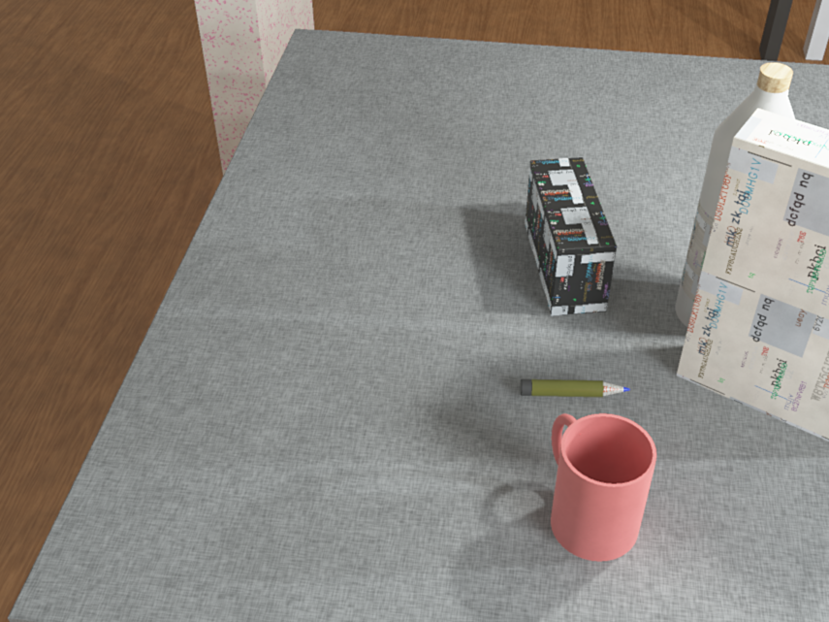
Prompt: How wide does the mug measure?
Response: 8 cm

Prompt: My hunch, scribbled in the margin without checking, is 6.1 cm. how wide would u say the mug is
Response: 8 cm

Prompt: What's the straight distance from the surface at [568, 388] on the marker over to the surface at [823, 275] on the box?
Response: 28.1 cm

